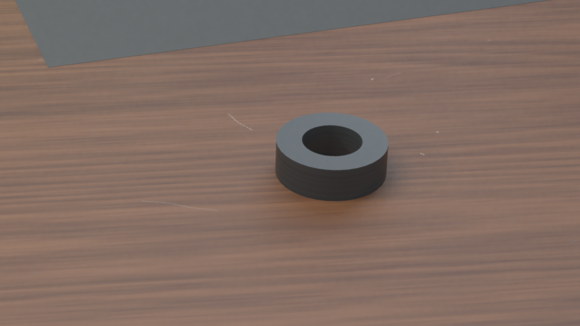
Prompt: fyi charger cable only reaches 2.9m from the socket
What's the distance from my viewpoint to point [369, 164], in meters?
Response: Around 0.937 m.

